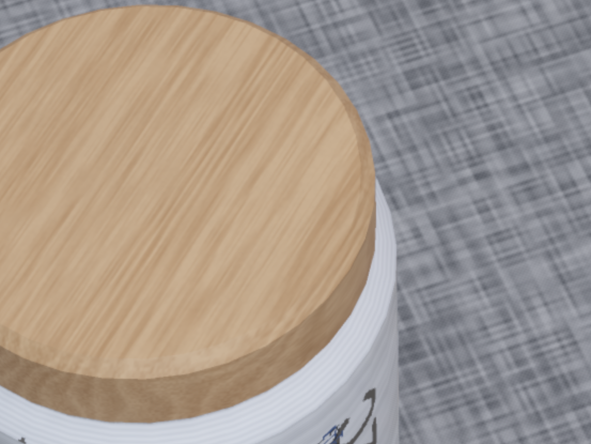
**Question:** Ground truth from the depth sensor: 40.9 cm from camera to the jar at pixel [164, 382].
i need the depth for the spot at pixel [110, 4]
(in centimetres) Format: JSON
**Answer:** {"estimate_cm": 57.5}

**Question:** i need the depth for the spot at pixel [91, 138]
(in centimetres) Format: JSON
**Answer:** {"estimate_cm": 42.7}

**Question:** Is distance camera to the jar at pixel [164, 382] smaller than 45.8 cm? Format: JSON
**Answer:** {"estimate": true}

